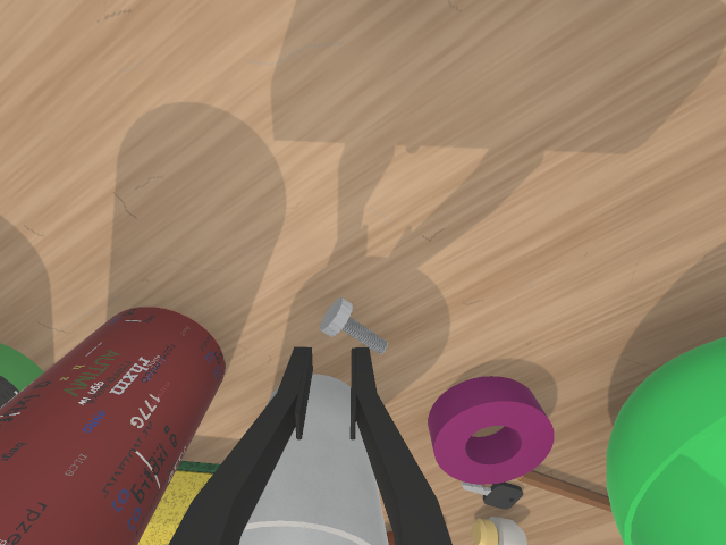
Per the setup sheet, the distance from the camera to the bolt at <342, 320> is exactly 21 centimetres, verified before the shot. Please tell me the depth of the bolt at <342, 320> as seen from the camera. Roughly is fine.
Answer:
21 centimetres
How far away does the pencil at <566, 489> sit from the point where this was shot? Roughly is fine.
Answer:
30 centimetres
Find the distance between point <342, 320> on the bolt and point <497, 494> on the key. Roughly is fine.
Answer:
25 centimetres
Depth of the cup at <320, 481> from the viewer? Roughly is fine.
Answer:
17 centimetres
